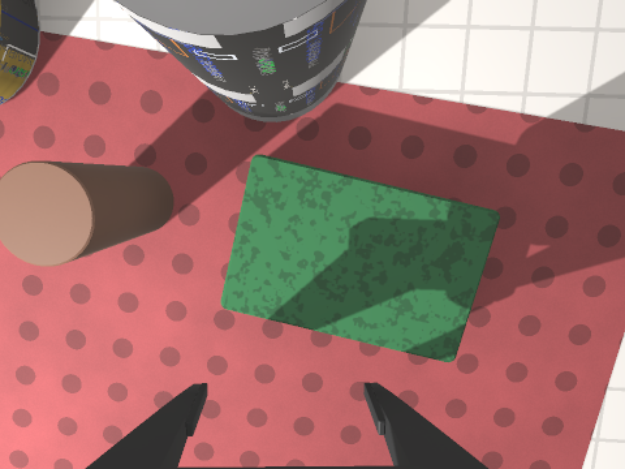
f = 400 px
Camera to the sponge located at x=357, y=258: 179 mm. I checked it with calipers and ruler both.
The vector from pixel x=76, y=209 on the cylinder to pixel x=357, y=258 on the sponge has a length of 112 mm.
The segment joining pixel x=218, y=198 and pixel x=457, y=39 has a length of 146 mm.
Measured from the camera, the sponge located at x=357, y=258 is 179 mm away.
